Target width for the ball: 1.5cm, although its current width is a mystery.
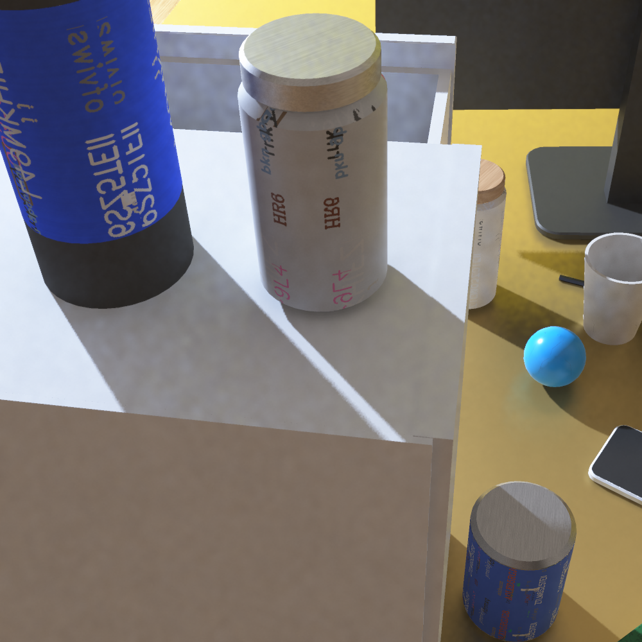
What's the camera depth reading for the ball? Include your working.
Physical size ≈ 5.5 cm
Endpoints: (524, 356), (585, 356)
Size in pixels = 585 − 524 = 61 px
Focal length ≈ 960 px
Distance from the camera = focal length × physical size ÷ size in pixels = 960 × 5.5 ÷ 61 = 86.6 cm
